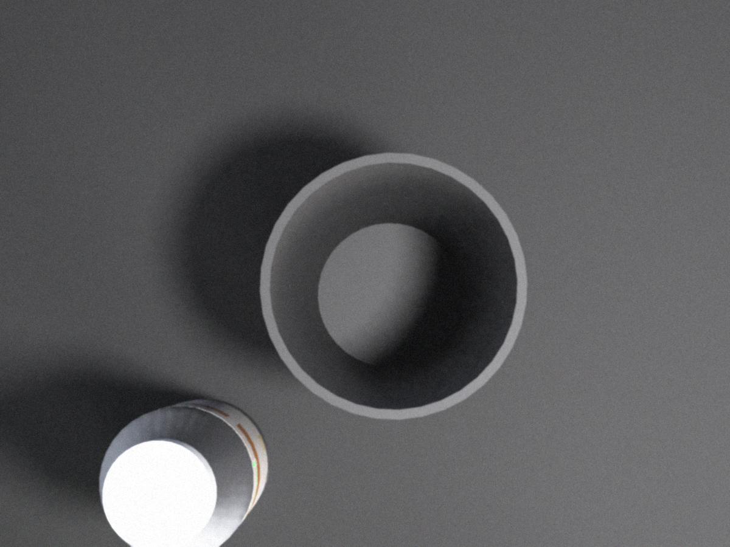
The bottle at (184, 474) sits 18.6 inches from the camera.
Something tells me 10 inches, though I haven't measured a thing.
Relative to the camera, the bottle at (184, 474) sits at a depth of 18.6 inches.
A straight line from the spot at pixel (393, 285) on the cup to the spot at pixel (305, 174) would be 2 inches long.
